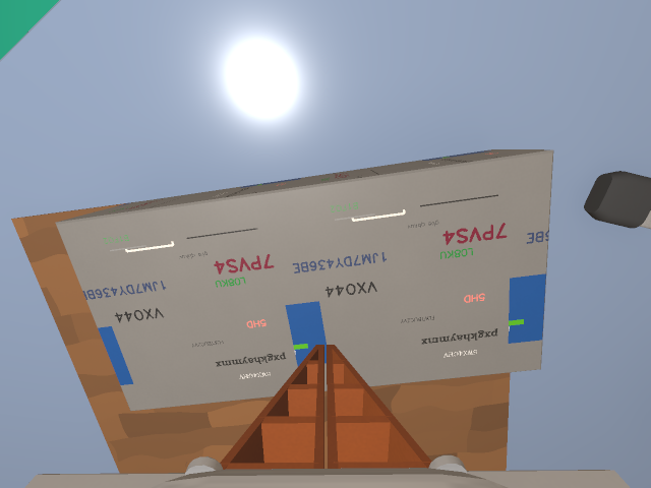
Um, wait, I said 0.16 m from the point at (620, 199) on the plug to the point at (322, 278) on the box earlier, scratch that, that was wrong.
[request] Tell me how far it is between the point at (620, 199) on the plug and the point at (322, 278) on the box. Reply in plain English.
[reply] 0.139 m
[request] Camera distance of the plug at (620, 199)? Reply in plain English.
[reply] I'd say 0.141 m.
